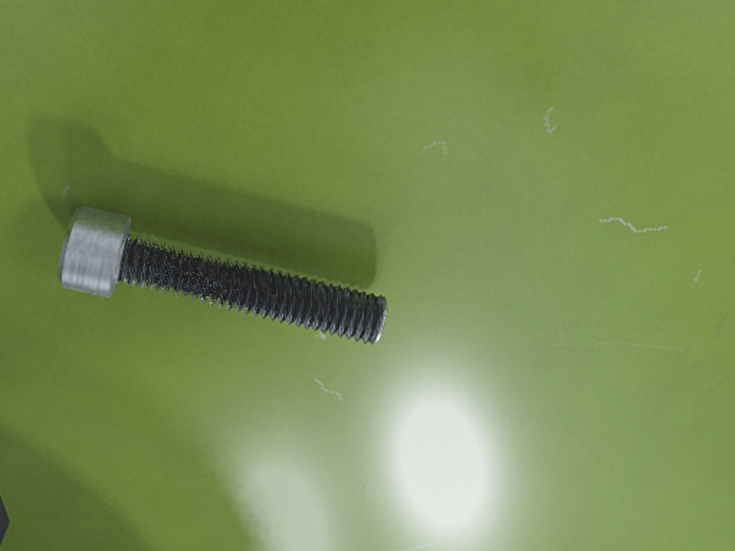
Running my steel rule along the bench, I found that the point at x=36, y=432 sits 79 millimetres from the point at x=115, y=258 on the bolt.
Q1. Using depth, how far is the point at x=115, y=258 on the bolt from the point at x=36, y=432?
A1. 79 millimetres

